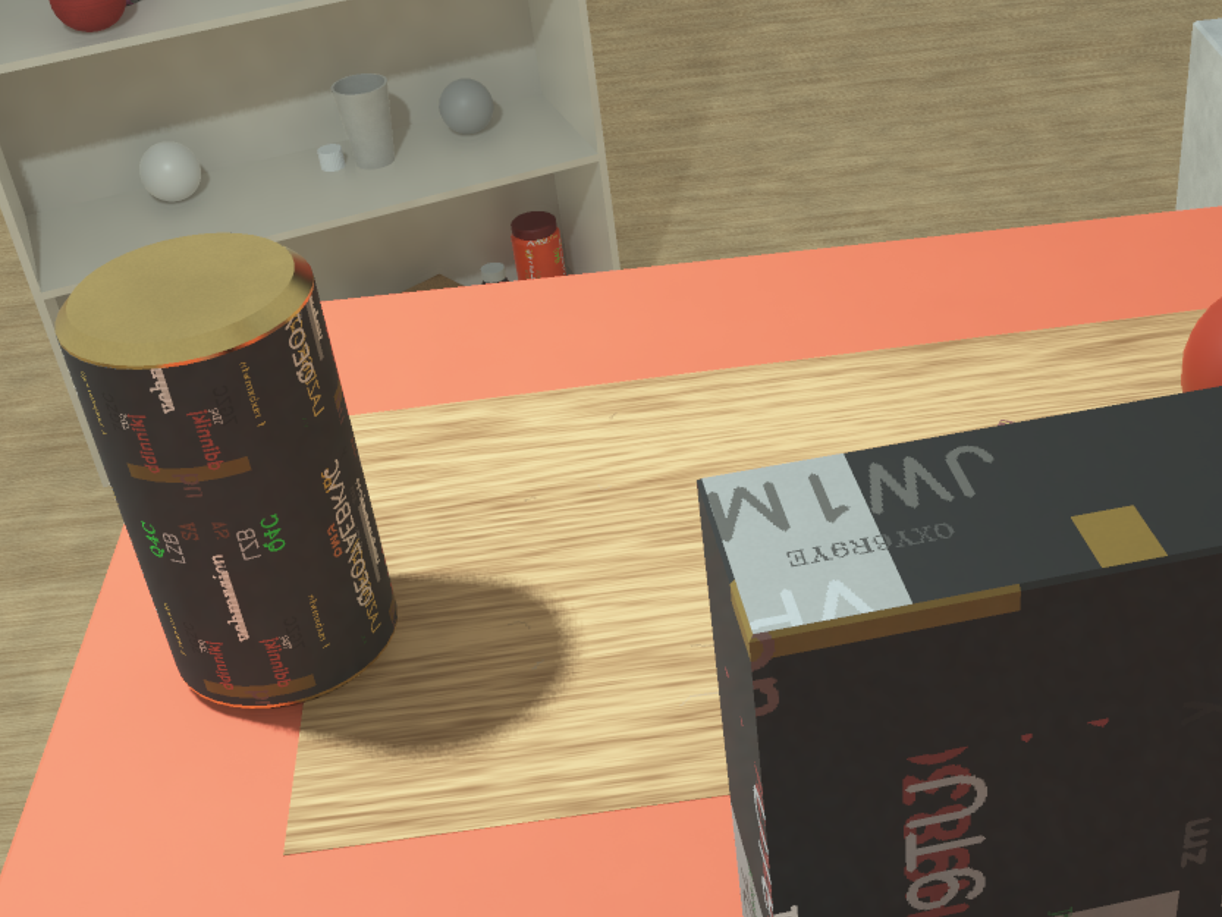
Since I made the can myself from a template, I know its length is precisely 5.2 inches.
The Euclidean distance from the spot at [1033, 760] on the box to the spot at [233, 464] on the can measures 9.5 inches.
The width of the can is 2.5 inches.
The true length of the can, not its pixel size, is 5.2 inches.
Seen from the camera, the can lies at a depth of 16.7 inches.
